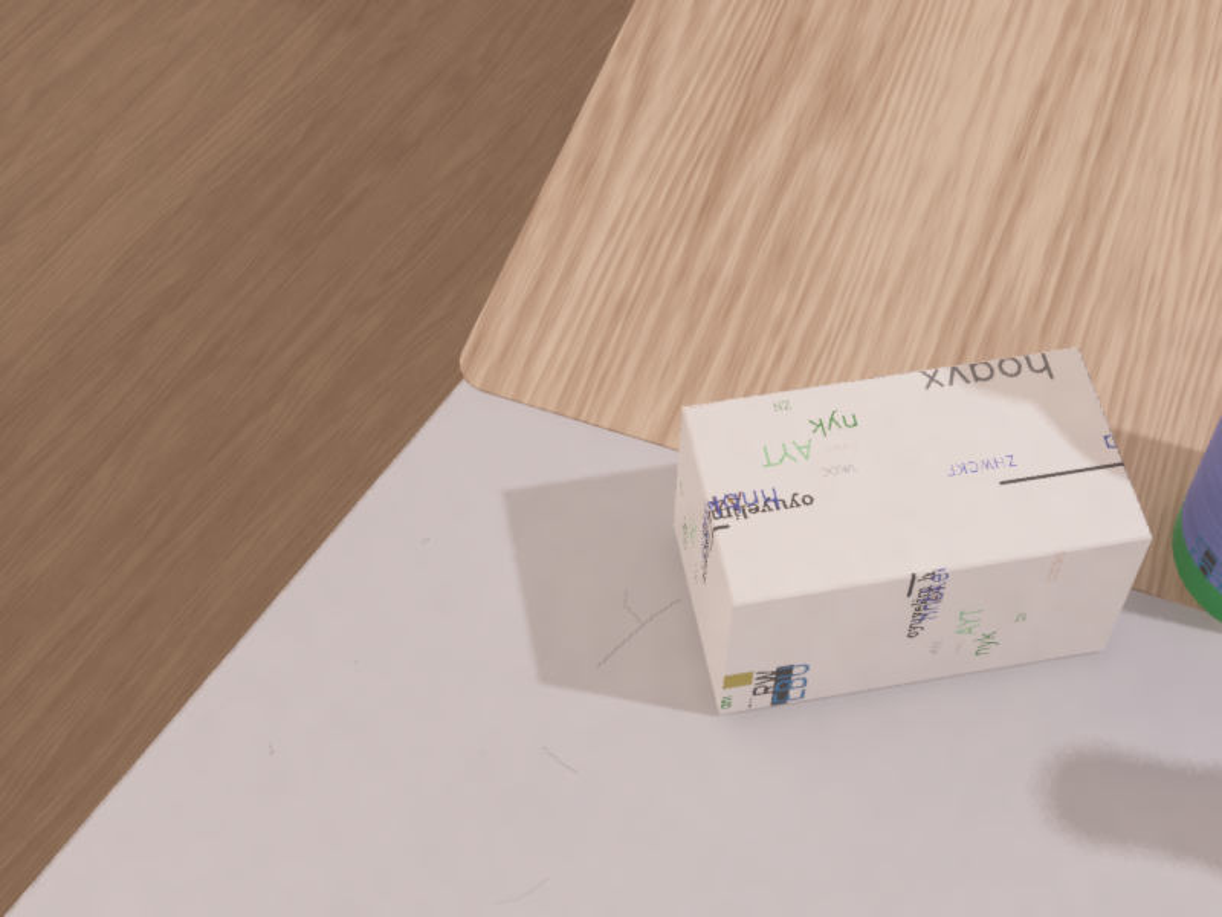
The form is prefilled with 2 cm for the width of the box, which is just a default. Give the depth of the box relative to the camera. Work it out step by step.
Actual size ≈ 10.2 cm
Endpoints: (886, 376), (936, 677)
Size in pixels = sqrt((936 - 886)^2 + (677 - 376)^2) = 305 px
Focal length ≈ 2120 px
Depth = focal length * actual size / size in pixels = 2120 * 10.2 / 305 = 70.9 cm
